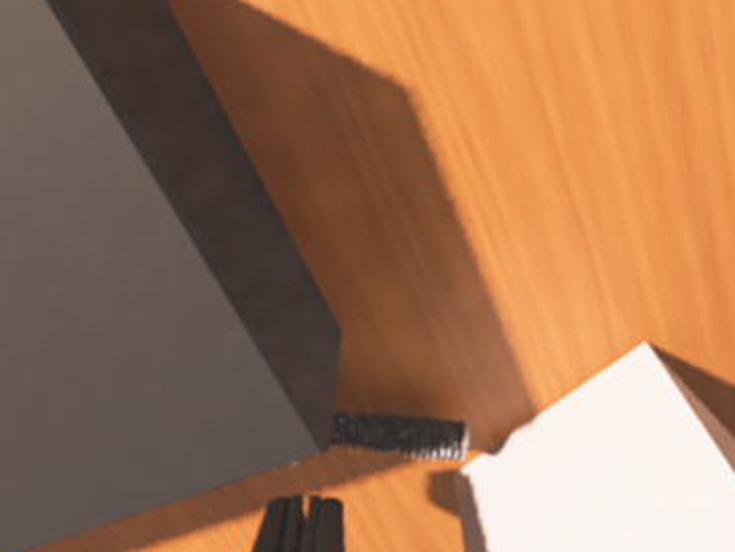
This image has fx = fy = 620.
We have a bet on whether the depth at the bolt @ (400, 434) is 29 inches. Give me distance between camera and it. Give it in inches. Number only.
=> 4.6
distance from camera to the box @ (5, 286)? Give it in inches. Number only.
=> 3
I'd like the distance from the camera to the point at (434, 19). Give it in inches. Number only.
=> 3.5
